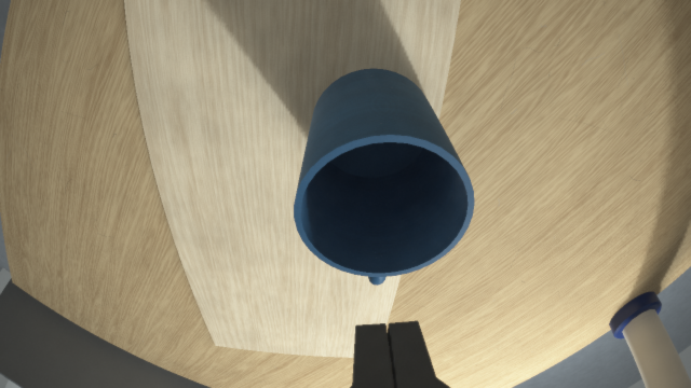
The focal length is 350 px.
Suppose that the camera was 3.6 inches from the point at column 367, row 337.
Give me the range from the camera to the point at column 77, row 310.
13.6 inches.
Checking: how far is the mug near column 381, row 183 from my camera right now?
8.3 inches.
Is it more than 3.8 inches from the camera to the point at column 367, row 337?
No.
